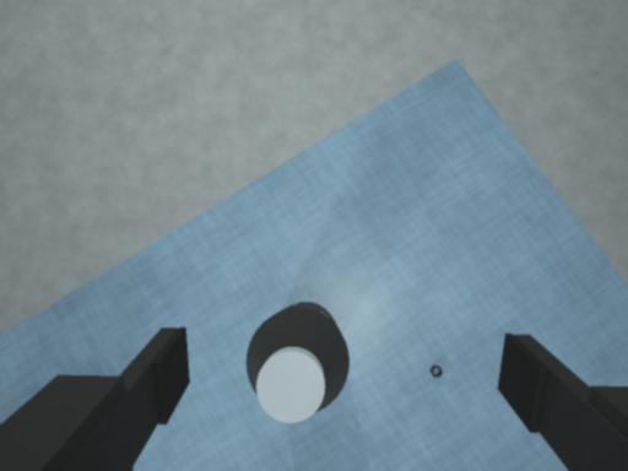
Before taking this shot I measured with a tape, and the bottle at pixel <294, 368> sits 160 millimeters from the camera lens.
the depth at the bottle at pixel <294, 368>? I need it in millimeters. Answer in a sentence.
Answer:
The camera depth at the bottle at pixel <294, 368> is 160 millimeters.
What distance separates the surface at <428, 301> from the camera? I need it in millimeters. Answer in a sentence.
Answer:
The camera sees the surface at <428, 301> at a depth of 349 millimeters.
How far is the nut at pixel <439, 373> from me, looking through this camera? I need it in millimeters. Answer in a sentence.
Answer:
Seen from the camera, the nut at pixel <439, 373> lies at a depth of 336 millimeters.
